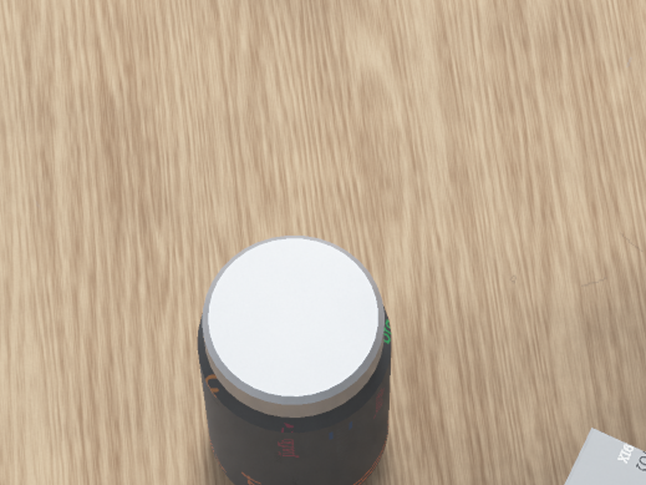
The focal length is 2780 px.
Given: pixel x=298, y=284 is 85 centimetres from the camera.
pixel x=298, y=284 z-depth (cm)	85
